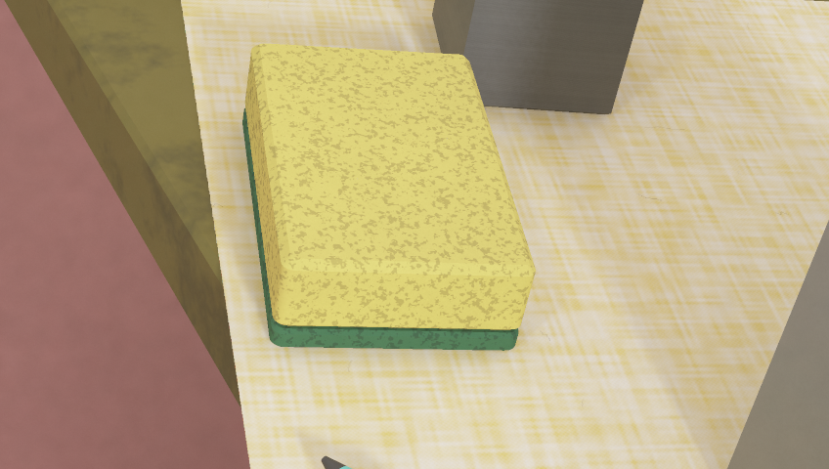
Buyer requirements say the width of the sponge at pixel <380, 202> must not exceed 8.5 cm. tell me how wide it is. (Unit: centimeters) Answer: 7 cm
